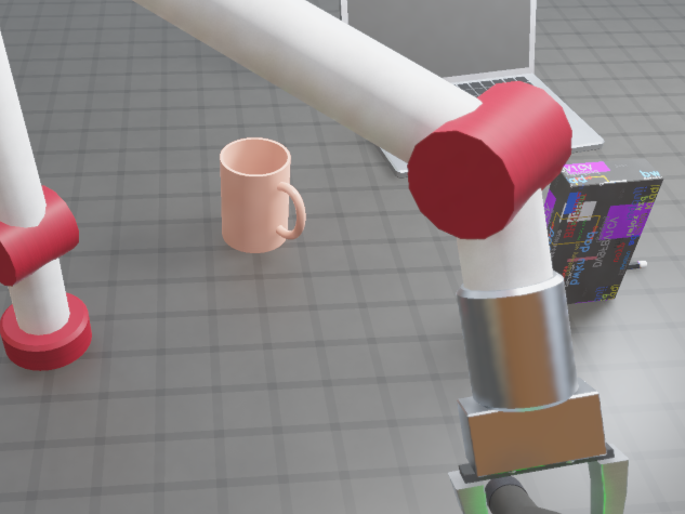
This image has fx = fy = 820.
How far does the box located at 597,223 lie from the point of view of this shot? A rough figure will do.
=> 84 cm.
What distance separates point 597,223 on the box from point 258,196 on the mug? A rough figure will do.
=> 35 cm.
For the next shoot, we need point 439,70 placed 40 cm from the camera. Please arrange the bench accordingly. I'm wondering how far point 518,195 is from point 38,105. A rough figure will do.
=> 91 cm.
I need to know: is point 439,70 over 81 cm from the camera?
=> Yes.
